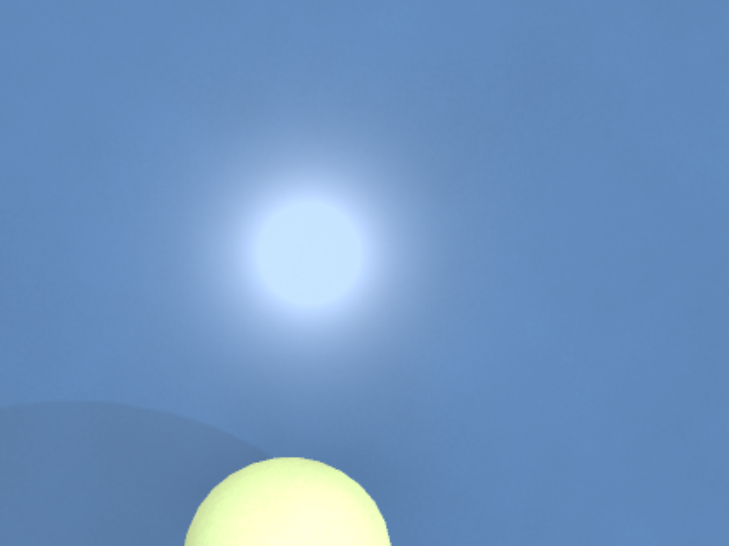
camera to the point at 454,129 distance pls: 23 cm
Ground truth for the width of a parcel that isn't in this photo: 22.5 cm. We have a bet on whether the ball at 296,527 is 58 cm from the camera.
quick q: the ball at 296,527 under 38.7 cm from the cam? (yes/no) Yes
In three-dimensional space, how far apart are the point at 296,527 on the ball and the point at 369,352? 4.9 cm
